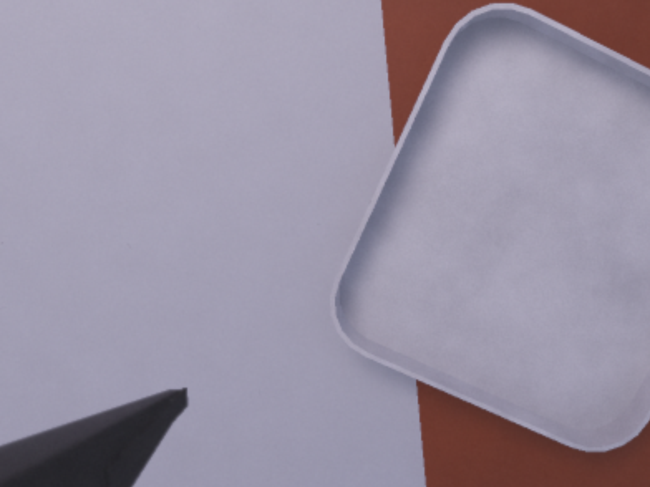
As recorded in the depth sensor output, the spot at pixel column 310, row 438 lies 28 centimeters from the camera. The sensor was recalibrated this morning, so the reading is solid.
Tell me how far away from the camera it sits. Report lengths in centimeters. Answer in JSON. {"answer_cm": 28}
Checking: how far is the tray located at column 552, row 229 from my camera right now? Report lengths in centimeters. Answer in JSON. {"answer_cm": 24}
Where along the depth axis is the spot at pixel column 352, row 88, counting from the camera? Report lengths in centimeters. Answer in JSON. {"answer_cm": 25}
